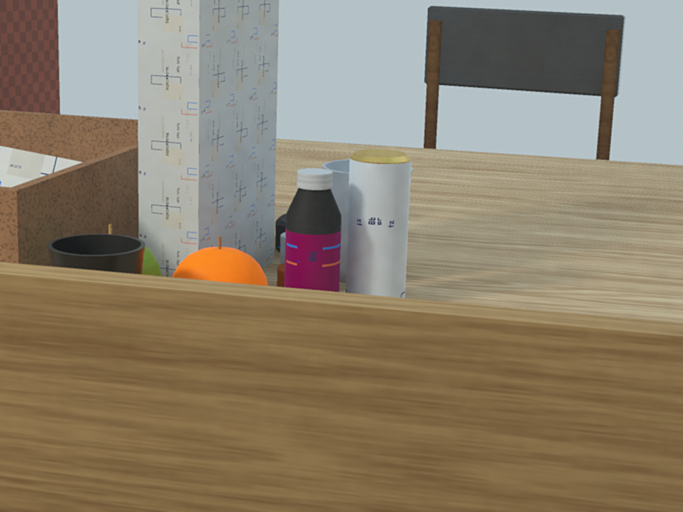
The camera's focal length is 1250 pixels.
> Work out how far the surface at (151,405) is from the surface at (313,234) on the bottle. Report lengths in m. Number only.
0.48
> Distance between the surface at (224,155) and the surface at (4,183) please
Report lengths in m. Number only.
0.23
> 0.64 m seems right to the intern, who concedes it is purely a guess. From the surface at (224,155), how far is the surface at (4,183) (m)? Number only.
0.23
